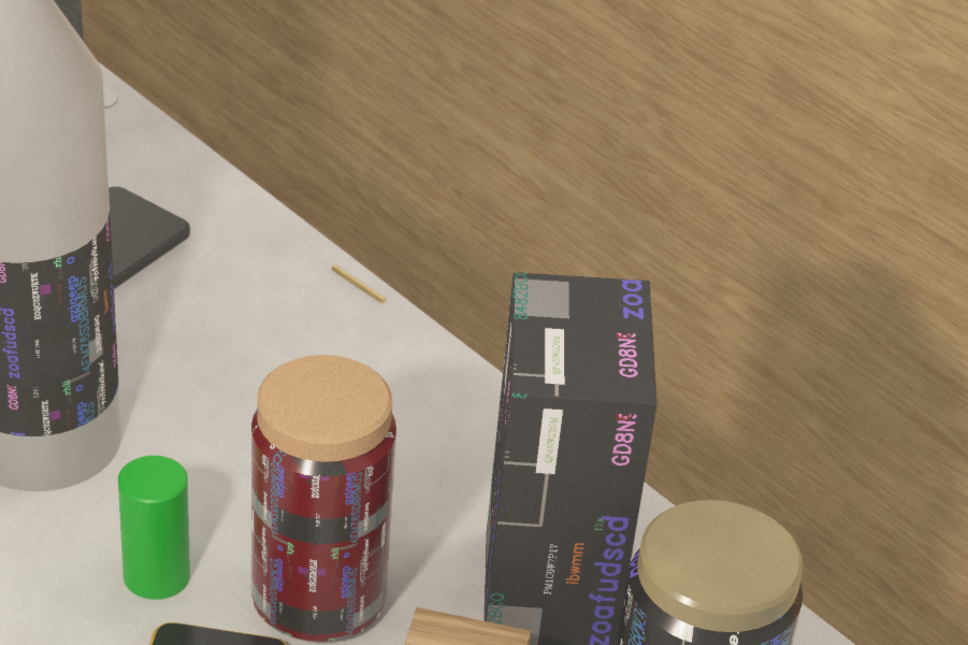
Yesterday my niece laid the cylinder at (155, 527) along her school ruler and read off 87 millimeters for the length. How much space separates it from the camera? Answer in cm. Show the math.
True size = 8.7 cm (your figure)
Edges: (152, 456), (157, 599)
Apparent size = sqrt((157 - 152)**2 + (599 - 456)**2) = 143 px
Focal length ~ 2200 px
Depth = focal length * true size / apparent size = 2200 * 8.7 / 143 = 133.8 cm
